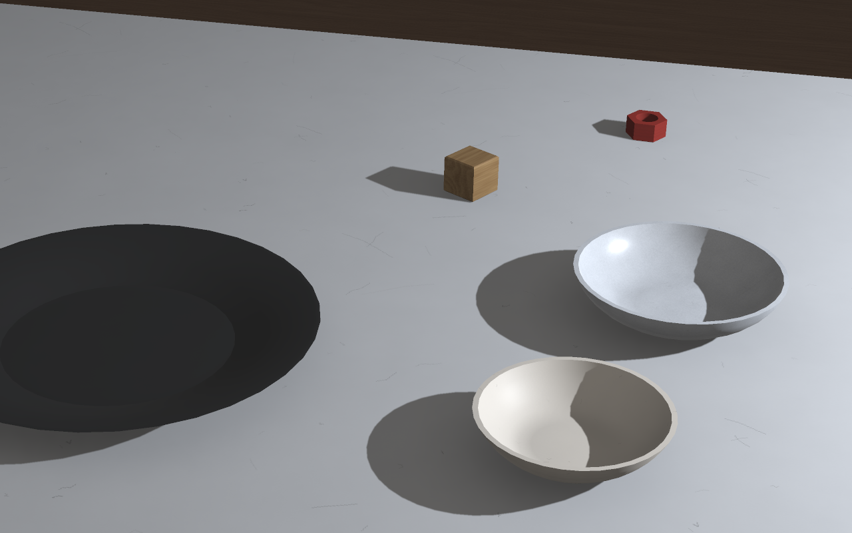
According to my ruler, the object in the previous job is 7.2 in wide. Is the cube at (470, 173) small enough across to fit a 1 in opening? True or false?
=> false
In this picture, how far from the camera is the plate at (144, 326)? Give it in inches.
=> ~37.2 in
